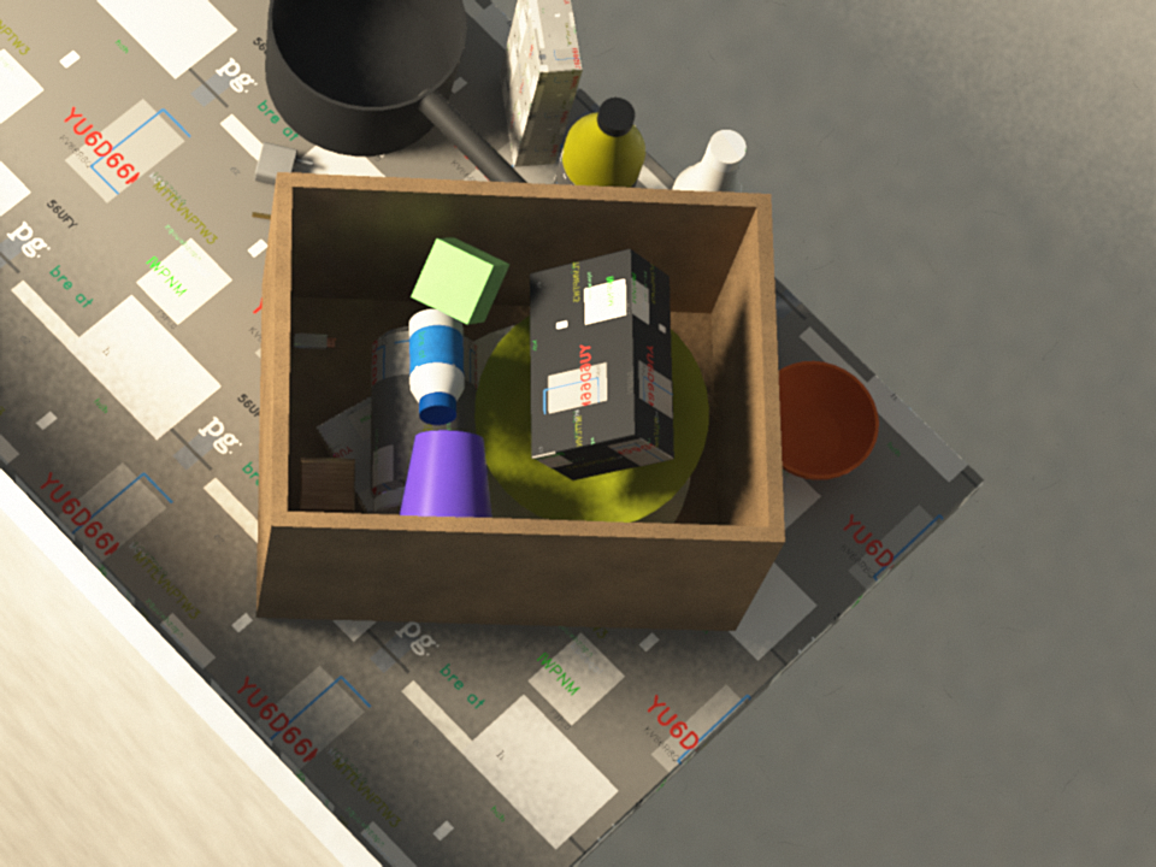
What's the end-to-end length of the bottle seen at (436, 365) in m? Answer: 0.09
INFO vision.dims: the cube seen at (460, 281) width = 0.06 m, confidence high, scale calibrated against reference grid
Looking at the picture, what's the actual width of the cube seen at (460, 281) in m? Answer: 0.06
